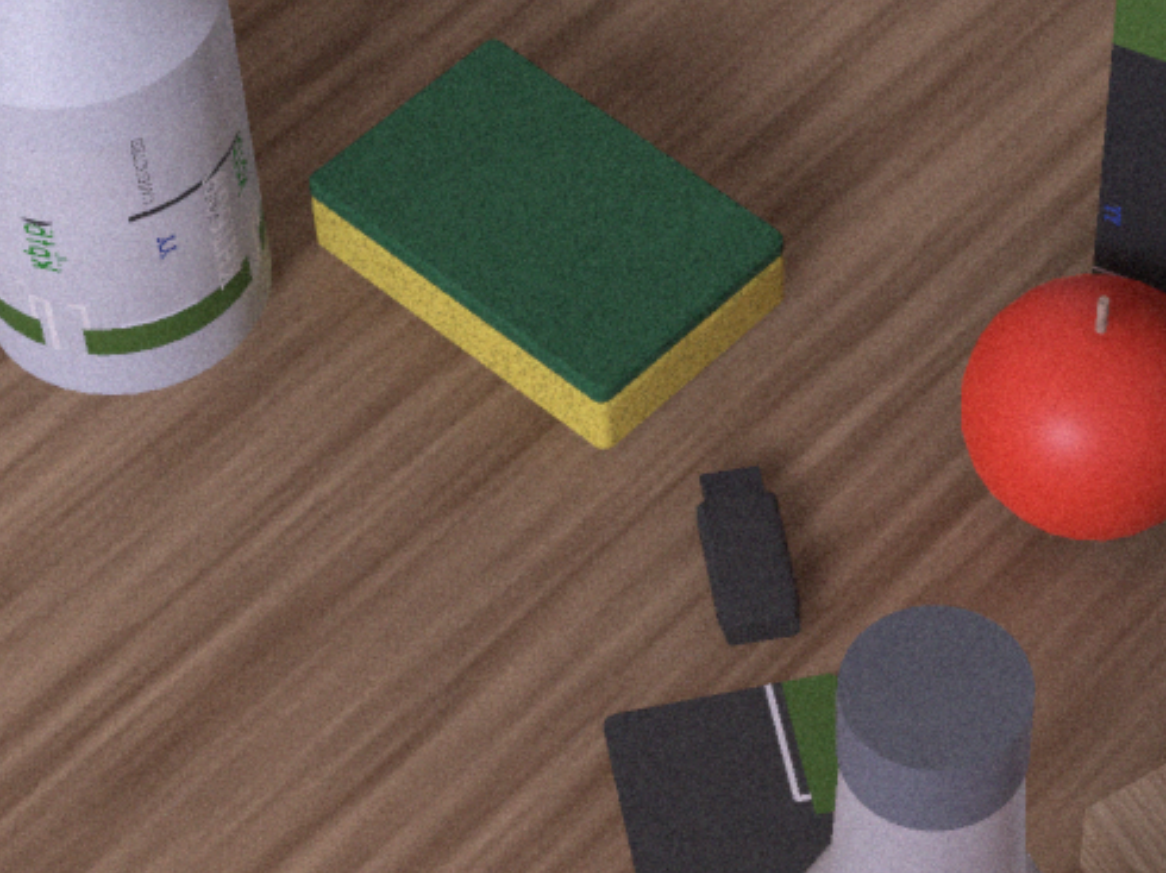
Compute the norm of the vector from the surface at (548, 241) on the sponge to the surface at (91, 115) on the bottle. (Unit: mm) 121
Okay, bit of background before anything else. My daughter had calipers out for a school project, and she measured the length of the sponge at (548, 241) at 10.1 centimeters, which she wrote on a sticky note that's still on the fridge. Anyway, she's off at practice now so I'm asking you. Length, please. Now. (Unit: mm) 101
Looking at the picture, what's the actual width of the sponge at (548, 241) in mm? 68
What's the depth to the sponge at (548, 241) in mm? 903
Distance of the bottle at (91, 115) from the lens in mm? 829
